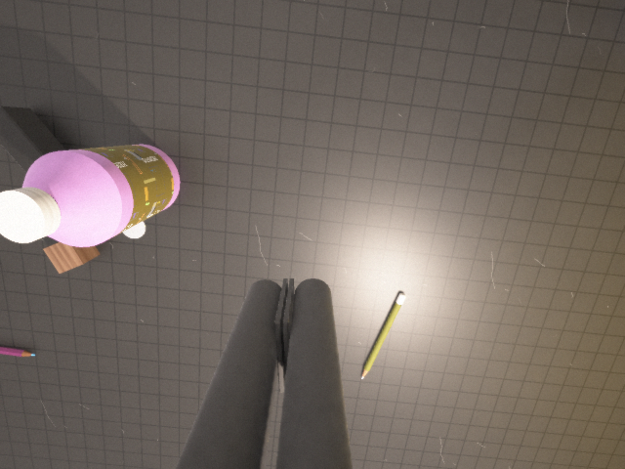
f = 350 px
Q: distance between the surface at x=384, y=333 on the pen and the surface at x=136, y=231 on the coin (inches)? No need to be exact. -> 11 inches
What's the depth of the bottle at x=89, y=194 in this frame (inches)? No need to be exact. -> 9 inches
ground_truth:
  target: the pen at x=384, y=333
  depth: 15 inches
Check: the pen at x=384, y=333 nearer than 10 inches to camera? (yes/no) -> No
